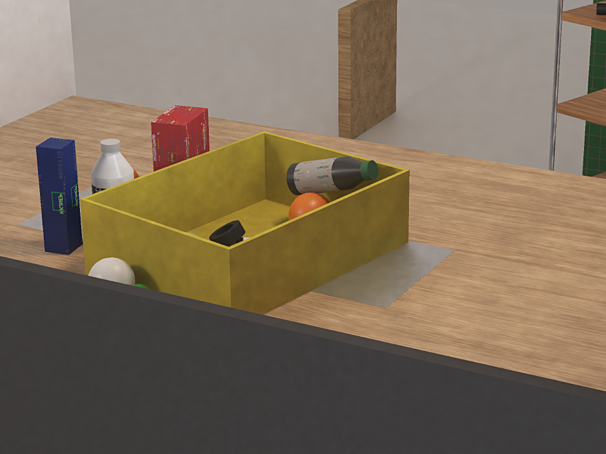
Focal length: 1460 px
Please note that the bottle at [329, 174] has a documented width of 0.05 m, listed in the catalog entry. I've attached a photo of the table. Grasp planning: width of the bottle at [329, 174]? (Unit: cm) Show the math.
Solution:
Physical size ≈ 5.0 cm (from the question)
No estimate is needed, so the answer is 5.0 cm.
